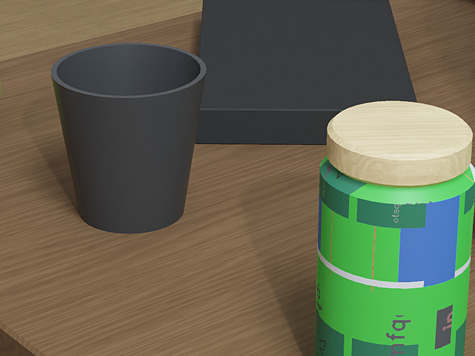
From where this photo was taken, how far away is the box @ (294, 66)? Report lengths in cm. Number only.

98.9

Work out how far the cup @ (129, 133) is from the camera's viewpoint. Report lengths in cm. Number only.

79.1

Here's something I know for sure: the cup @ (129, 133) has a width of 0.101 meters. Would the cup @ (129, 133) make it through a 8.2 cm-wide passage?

no

